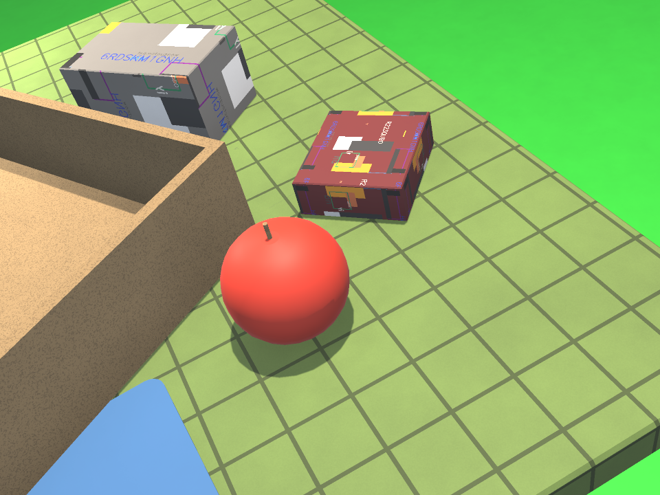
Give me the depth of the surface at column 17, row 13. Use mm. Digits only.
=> 2604
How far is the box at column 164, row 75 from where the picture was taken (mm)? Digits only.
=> 529
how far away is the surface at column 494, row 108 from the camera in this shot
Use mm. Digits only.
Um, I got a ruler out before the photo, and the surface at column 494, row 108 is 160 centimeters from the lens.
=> 1600
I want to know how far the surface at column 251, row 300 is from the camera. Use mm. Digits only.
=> 364
